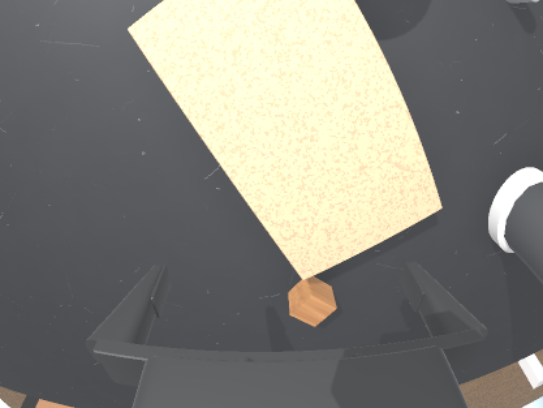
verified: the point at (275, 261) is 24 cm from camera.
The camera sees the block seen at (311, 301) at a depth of 22.5 cm.
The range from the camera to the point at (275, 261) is 24 cm.
